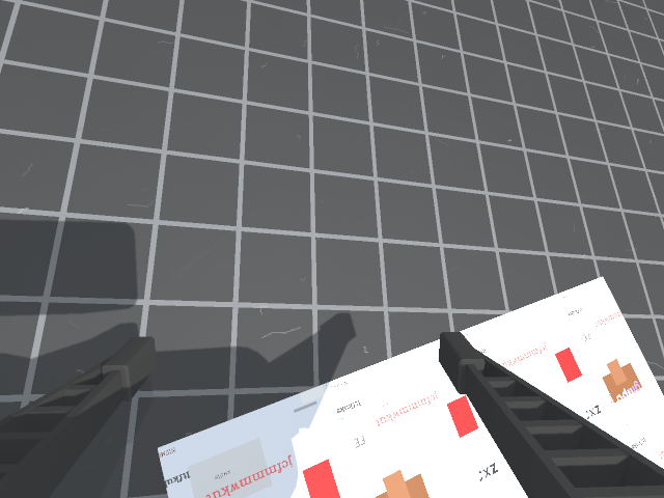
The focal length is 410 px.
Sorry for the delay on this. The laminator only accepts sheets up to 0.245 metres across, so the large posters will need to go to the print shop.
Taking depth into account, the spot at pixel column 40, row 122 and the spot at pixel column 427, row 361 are 0.169 metres apart.
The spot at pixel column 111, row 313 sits 0.135 metres from the camera.
